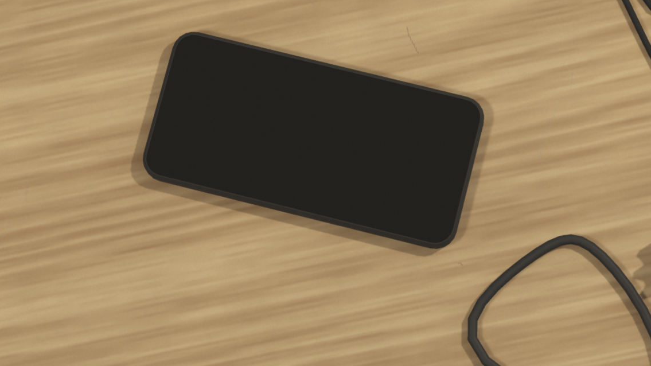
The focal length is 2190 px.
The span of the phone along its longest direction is 6 inches.
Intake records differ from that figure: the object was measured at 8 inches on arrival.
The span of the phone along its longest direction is 8 inches.
